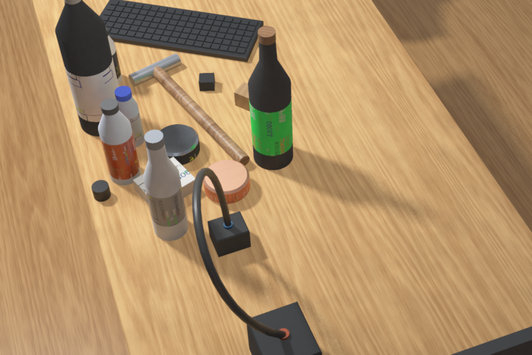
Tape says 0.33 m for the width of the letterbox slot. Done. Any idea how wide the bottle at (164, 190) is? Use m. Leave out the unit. 0.06
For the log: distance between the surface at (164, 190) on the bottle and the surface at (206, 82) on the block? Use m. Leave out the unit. 0.4
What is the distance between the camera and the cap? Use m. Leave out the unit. 1.62
